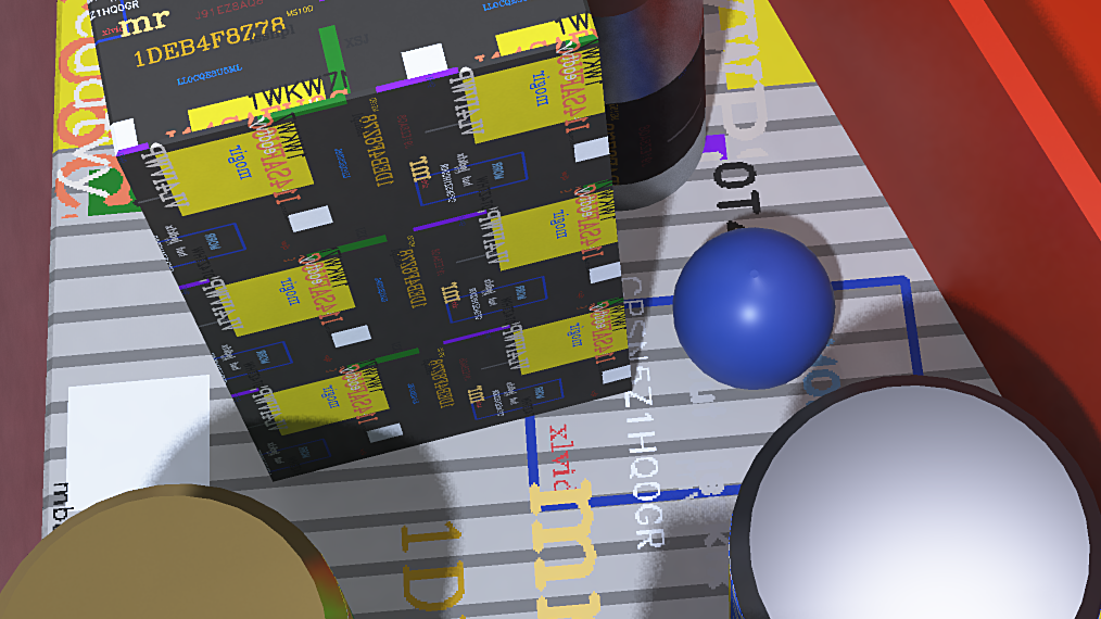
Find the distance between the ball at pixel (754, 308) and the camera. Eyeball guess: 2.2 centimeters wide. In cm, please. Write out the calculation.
Actual size ≈ 3.9 cm
Opposite edges: (673, 308), (834, 308)
Size in pixels = 834 − 673 = 161 px
Focal length ≈ 2460 px
Distance = focal length × actual size / size in pixels = 2460 × 3.9 / 161 = 59.6 cm
